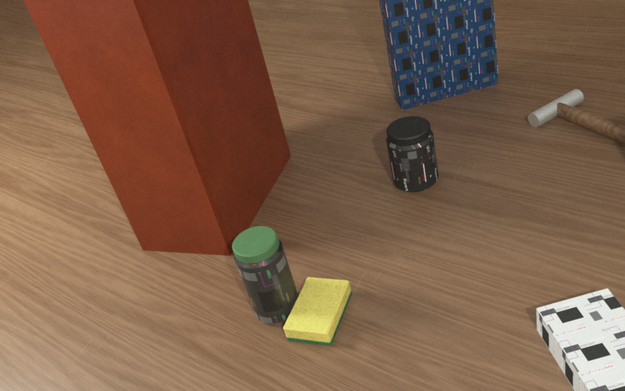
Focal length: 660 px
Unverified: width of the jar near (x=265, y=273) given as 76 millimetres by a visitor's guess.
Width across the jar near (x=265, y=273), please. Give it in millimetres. 64 millimetres
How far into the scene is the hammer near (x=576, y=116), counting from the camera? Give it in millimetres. 1141 millimetres
